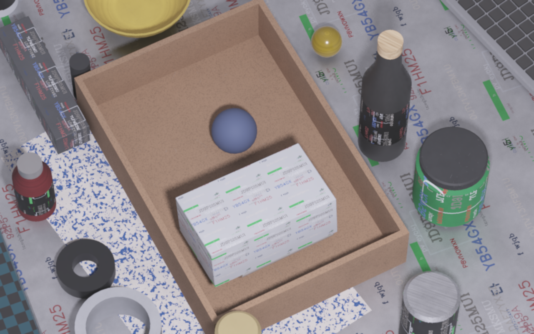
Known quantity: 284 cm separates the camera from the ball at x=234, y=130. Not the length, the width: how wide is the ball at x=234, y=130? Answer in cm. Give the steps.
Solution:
Depth ≈ 284.0 cm, as given
Edge pixels: (211, 130), (257, 130)
Apparent size = 257 - 211 = 46 px
Focal length ≈ 2300 px
Physical size = depth * apparent size / focal length = 284.0 * 46 / 2300 = 5.7 cm
